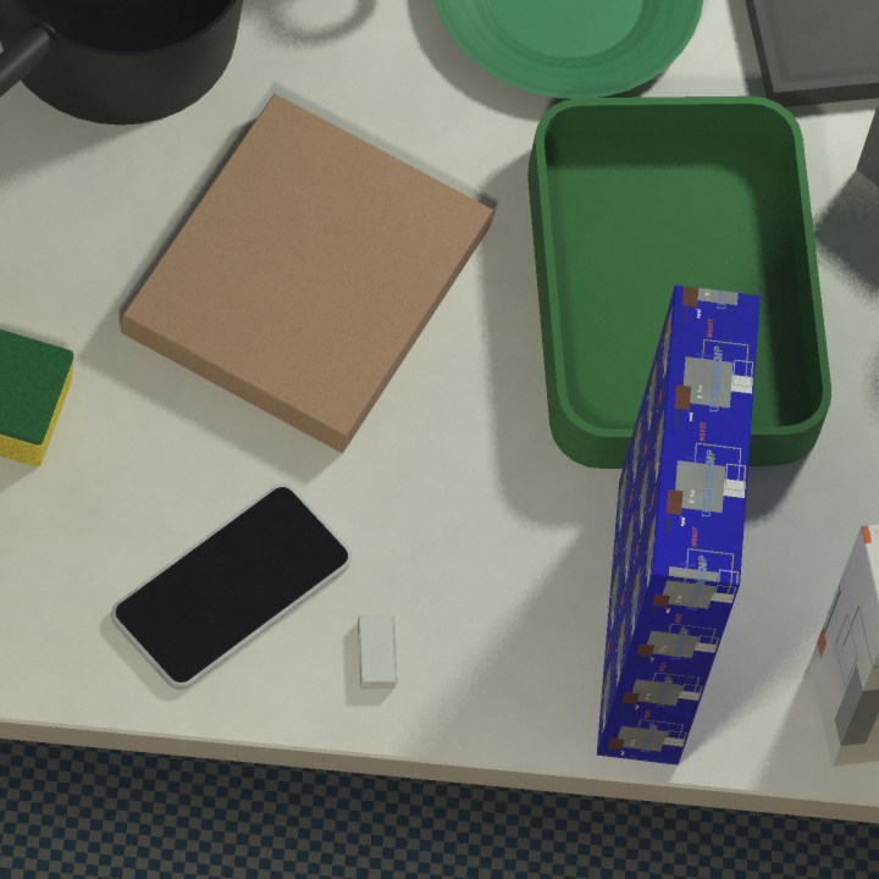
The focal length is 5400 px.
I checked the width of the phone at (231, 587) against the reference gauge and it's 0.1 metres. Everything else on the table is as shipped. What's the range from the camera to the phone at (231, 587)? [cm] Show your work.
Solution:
True size ≈ 10.0 cm, as given
Opposite edges: (198, 543), (263, 630)
Size in pixels = √((263 - 198)² + (630 - 543)²) = 109 px
Depth = focal length × true size / size in pixels = 5400 × 10.0 / 109 = 495.4 cm
